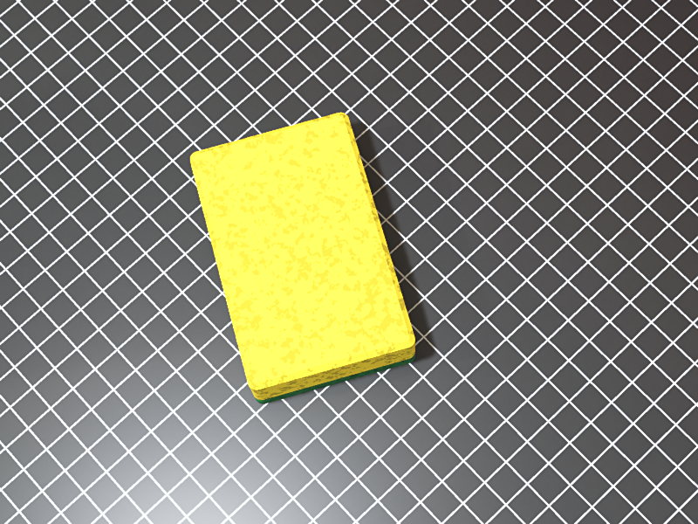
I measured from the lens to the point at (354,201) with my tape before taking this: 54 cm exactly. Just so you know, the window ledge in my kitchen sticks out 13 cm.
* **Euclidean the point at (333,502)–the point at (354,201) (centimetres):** 11
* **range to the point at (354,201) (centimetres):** 54
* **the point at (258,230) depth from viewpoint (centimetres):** 54
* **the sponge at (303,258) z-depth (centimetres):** 53
